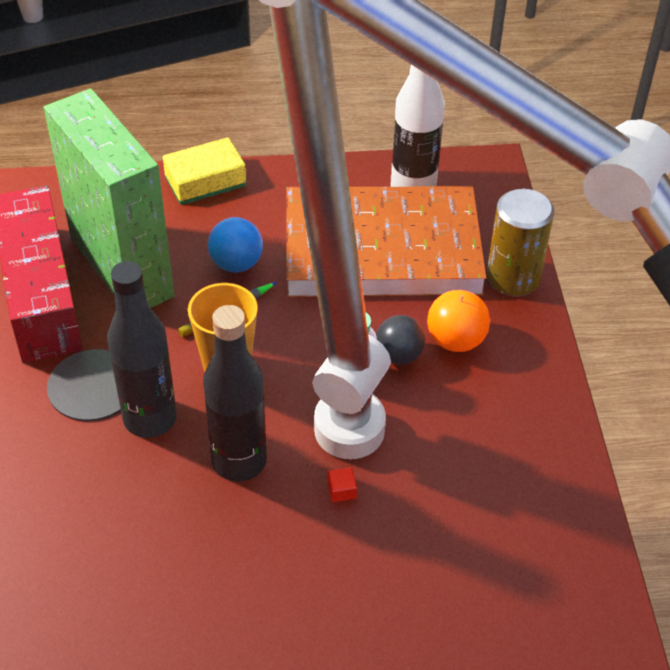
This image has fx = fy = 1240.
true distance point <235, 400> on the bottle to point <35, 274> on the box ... 34 cm
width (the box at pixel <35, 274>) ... 7 cm
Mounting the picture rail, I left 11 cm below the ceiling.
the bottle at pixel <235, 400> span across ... 6 cm
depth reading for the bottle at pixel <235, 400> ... 122 cm
